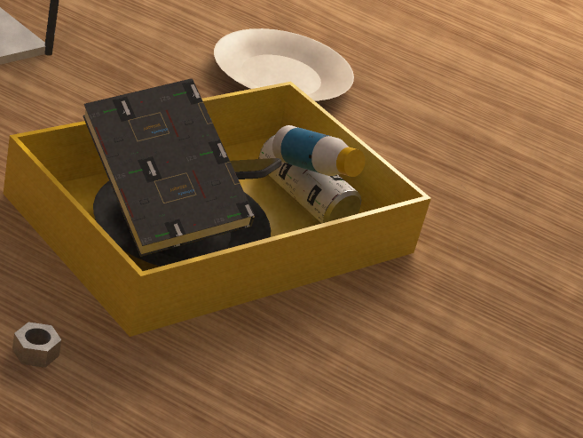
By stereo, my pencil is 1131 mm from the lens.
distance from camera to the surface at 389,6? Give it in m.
2.18 m or so.
